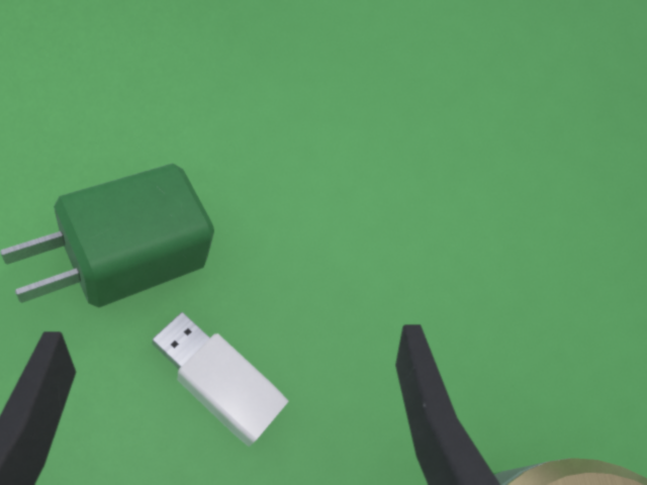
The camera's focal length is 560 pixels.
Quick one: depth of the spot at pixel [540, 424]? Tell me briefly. Depth: 189 mm.
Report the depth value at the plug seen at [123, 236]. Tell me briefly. Close to 148 mm.
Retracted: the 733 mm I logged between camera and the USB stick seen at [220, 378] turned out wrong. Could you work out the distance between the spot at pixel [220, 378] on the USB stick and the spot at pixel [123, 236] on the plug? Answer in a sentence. That's roughly 48 mm.
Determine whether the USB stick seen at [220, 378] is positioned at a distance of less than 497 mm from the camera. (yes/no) Yes
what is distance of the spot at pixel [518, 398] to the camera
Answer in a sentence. The depth is 191 mm.
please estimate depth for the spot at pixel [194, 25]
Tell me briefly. Approximately 230 mm.
